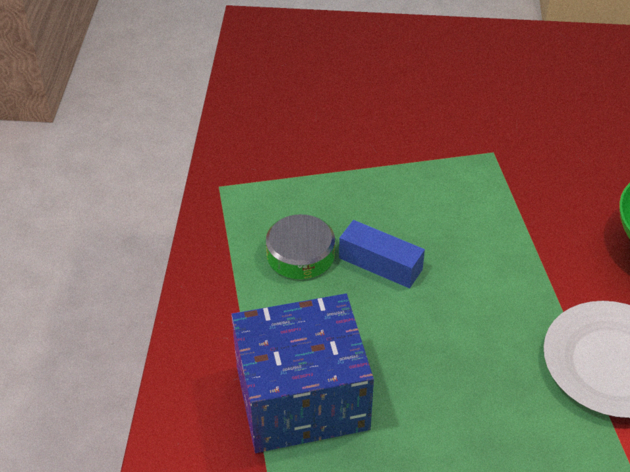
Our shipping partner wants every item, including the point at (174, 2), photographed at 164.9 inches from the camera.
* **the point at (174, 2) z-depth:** 115.6 inches
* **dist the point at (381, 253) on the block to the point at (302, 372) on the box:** 9.5 inches
